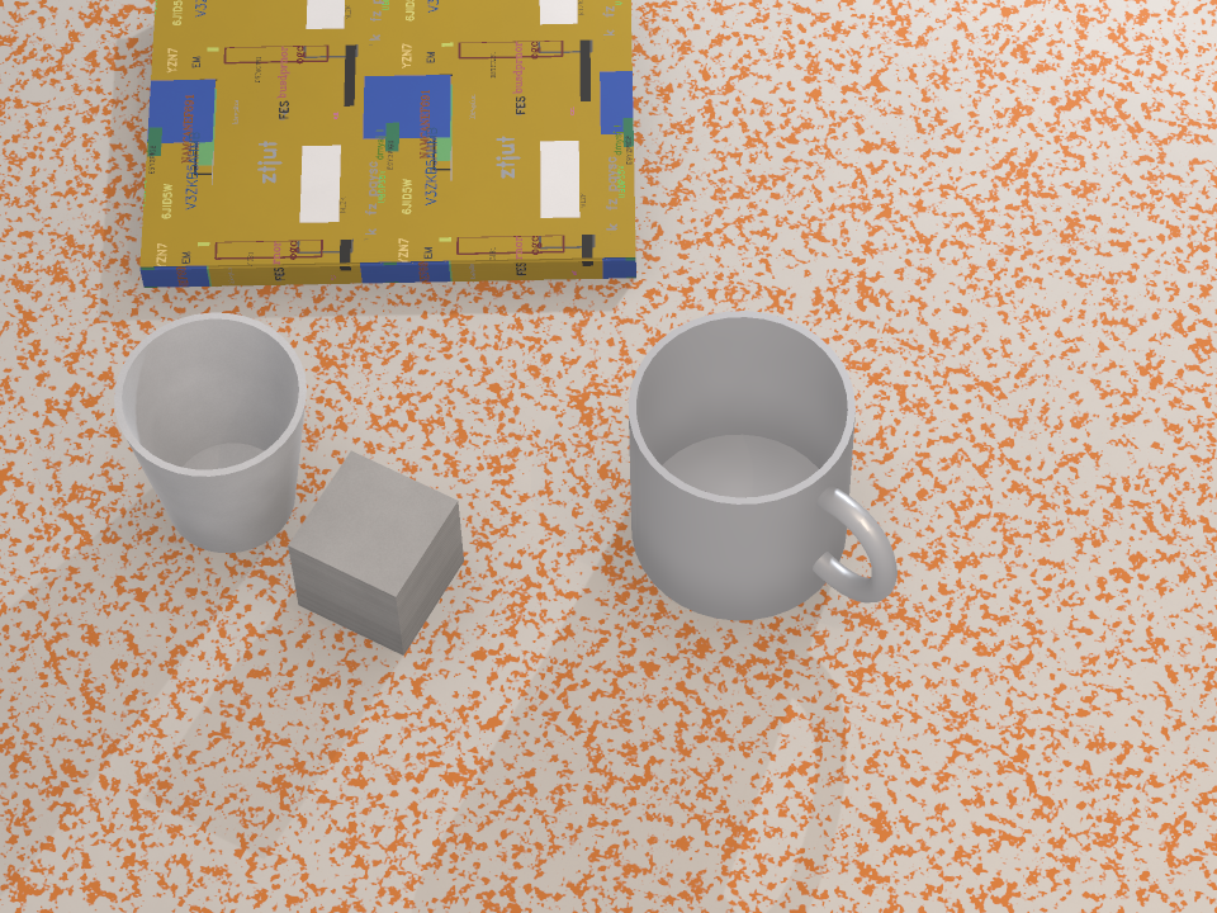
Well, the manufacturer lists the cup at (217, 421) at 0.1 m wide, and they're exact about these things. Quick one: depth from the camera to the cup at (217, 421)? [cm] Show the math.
Physical size = 10.0 cm (as stated)
Edges: (118, 421), (300, 441)
Size in pixels = √((300 - 118)² + (441 - 421)²) = 183 px
Focal length ≈ 3900 px
Distance from the camera = focal length × physical size / size in pixels = 3900 × 10.0 / 183 = 213.1 cm
